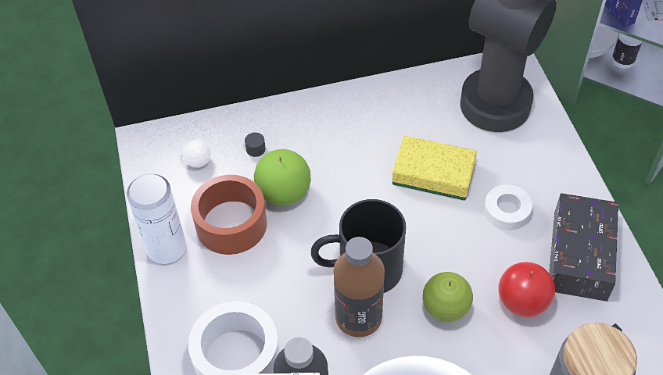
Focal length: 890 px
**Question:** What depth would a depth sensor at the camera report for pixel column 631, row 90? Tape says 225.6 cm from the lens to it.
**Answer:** 225.6 cm

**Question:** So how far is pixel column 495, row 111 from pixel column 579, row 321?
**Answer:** About 29.3 cm

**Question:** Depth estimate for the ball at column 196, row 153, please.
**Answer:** About 110.6 cm

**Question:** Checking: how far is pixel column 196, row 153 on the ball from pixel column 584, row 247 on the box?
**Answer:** About 47.6 cm

